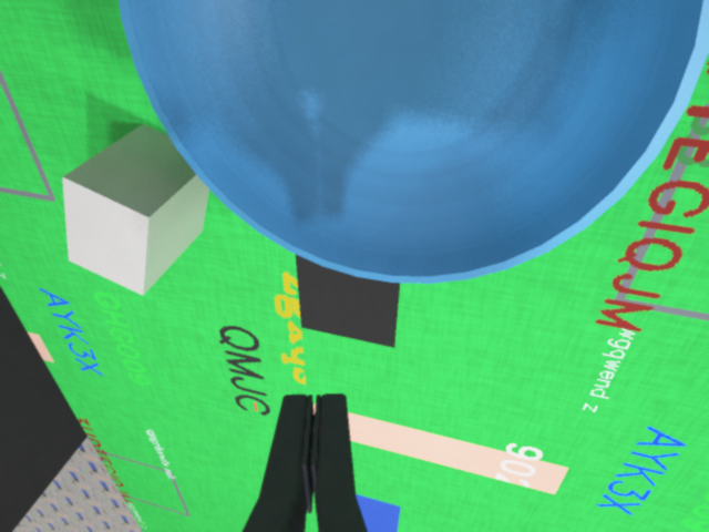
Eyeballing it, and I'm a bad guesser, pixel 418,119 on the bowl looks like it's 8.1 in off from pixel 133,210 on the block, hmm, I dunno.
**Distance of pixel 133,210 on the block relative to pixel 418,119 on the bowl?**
Approximately 4 in.

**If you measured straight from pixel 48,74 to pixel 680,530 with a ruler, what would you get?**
Looks like 14.8 in.

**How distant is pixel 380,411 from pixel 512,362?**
I'd say 3.3 in.

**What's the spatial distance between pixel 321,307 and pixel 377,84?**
roughly 4.4 in

